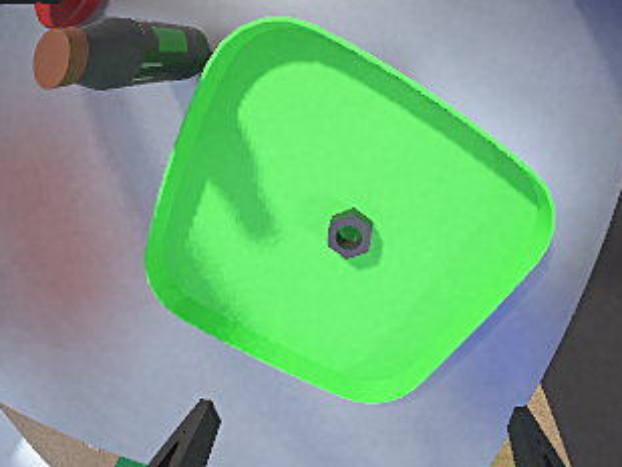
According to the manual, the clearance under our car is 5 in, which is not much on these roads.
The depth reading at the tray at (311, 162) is 10 in.
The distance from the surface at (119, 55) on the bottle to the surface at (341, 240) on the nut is 8 in.
